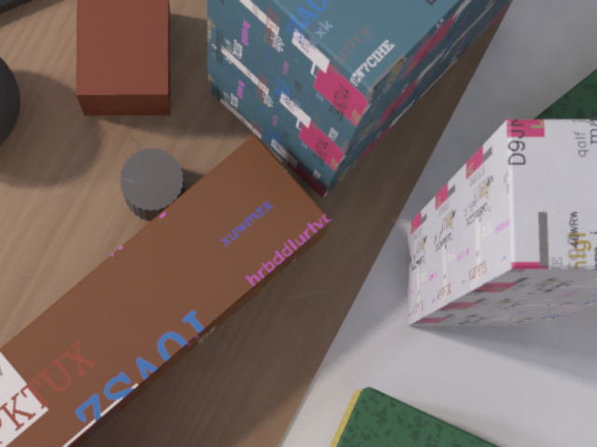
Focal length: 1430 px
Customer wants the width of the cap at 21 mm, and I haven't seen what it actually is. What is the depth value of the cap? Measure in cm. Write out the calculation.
True size ≈ 2.3 cm
Edges: (126, 200), (175, 159)
Apparent size = √((175 - 126)² + (200 - 159)²) = 64 px
Distance = focal length · true size / apparent size = 1430 · 2.3 / 64 = 51.4 cm
